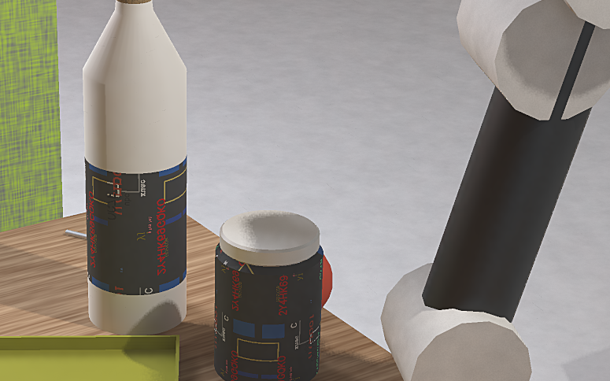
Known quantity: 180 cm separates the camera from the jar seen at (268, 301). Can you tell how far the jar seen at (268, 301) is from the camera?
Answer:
180 cm
